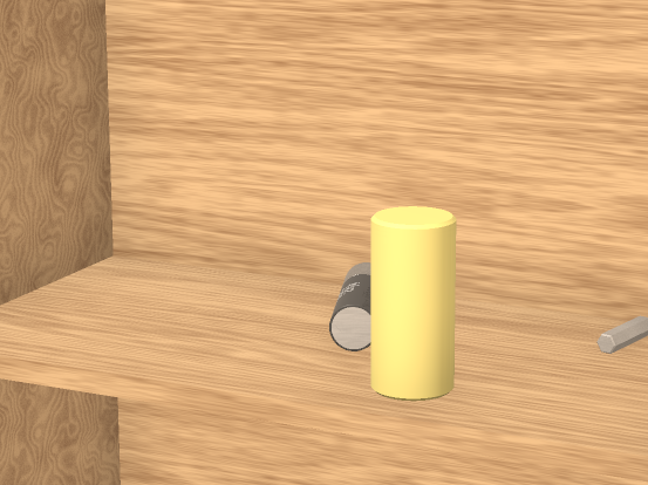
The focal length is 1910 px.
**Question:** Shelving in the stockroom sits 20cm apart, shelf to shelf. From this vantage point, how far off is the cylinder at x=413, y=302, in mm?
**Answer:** 748 mm.

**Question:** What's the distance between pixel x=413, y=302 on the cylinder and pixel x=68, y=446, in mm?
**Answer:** 279 mm.

